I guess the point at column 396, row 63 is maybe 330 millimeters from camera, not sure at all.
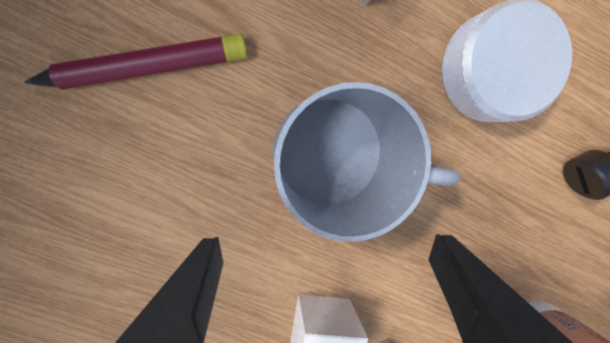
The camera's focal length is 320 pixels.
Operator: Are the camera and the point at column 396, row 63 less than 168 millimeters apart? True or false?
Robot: False
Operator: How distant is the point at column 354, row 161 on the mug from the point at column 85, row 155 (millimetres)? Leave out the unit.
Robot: 202
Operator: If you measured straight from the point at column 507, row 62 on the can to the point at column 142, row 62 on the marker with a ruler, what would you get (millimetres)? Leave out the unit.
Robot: 251
